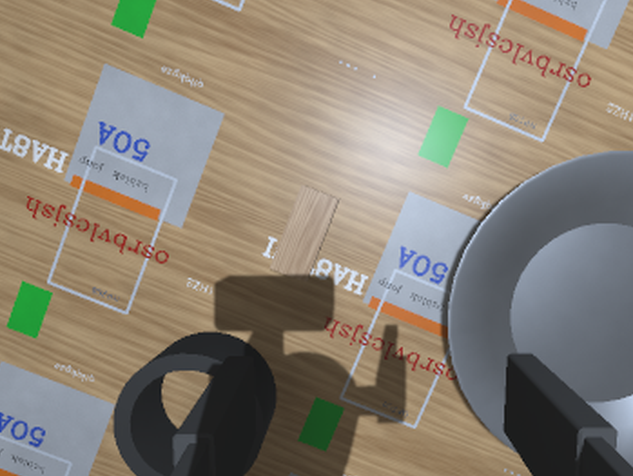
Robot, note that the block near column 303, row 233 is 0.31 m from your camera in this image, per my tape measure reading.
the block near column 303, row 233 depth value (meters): 0.31
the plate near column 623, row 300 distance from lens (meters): 0.307
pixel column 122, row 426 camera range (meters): 0.302
